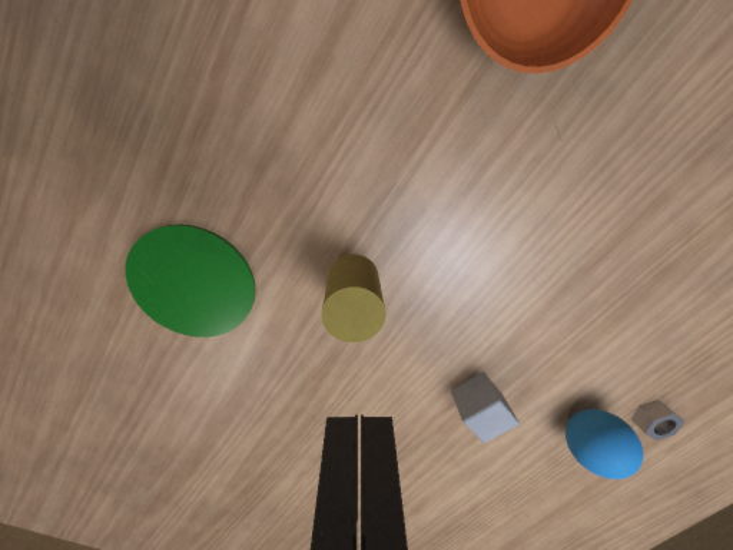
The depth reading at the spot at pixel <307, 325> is 0.249 meters.
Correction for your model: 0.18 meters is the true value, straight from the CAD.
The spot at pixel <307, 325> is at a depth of 0.18 meters.
